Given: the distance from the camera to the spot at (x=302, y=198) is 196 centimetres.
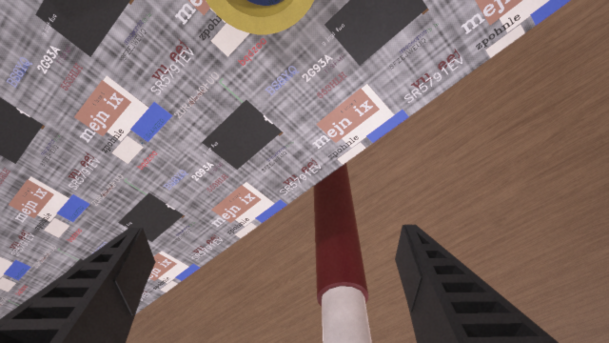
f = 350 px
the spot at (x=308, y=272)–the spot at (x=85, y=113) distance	199 centimetres
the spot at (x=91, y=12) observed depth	46 centimetres
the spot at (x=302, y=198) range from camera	196 centimetres
